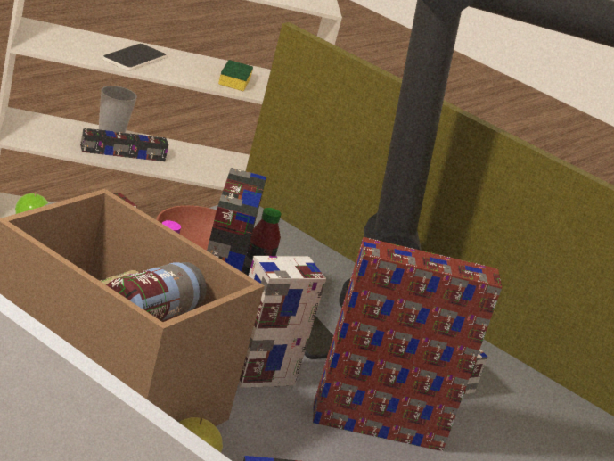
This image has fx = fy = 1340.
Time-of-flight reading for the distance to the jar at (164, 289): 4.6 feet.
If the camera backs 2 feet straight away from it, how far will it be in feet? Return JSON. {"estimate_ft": 6.6}
